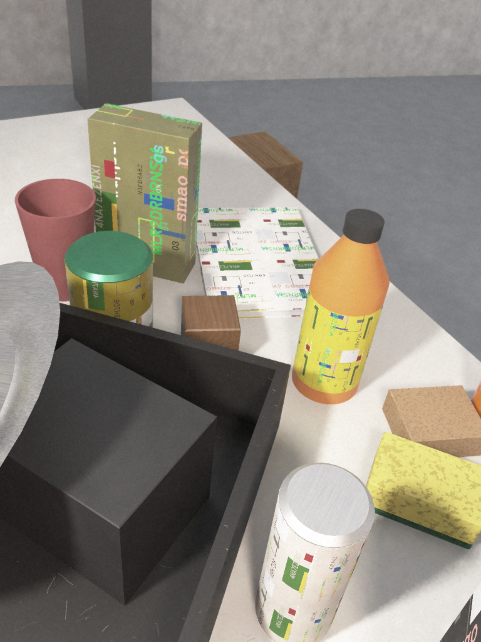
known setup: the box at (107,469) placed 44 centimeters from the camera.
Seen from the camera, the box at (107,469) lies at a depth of 44 centimeters.
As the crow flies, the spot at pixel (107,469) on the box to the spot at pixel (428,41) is 389 centimeters.
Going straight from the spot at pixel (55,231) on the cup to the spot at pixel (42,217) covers 2 centimeters.
